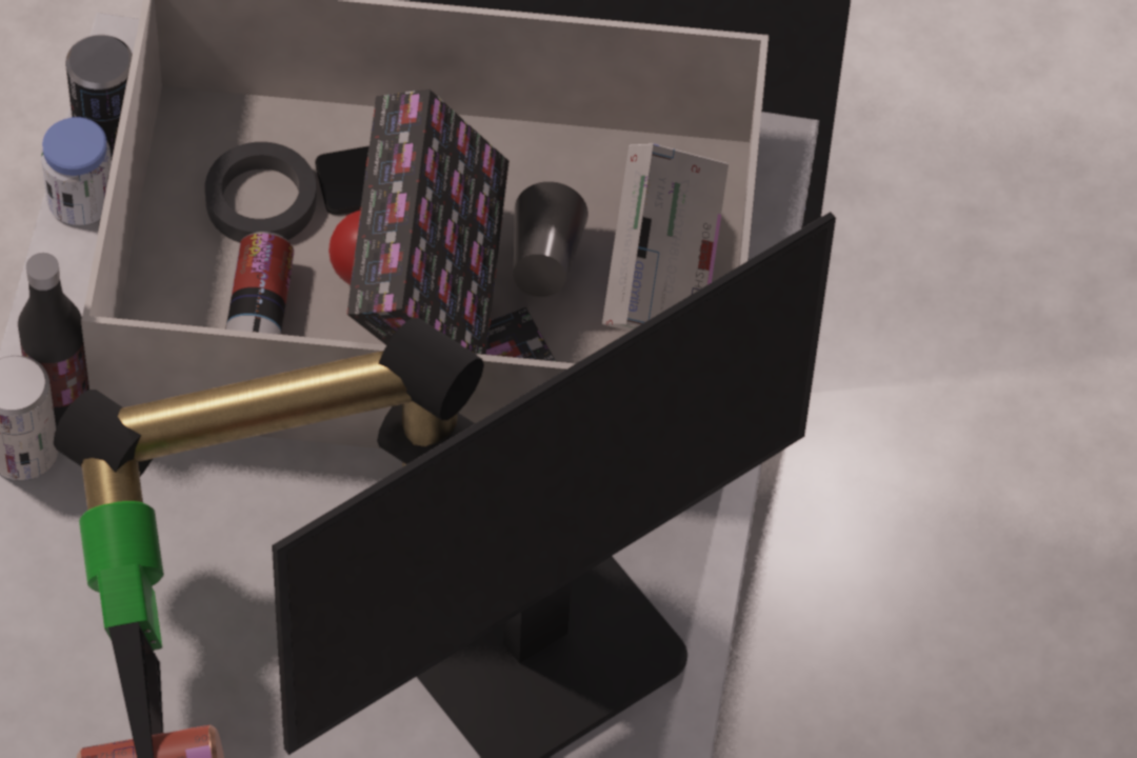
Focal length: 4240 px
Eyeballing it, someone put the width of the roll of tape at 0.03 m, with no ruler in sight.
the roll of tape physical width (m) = 0.11
